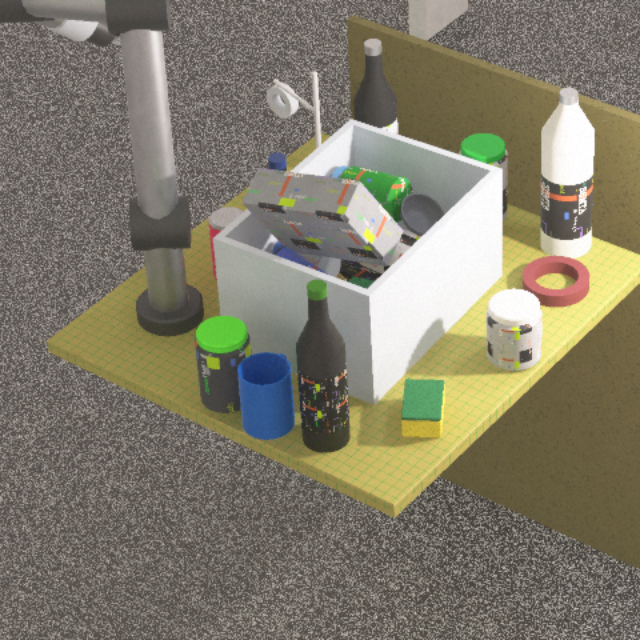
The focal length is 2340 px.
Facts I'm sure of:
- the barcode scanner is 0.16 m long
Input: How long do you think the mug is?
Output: ~0.14 m
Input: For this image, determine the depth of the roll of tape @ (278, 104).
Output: ~4.15 m
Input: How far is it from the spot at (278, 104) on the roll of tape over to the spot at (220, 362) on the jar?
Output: ~0.66 m
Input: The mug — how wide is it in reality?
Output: ~0.08 m
